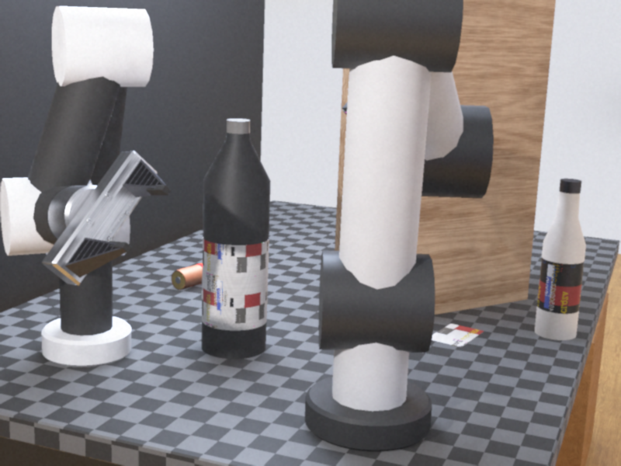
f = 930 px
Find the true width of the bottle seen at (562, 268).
0.06 m
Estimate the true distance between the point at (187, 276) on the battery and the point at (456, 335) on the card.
0.45 m
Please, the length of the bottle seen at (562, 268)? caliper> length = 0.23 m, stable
0.23 m
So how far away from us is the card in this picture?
1.34 m
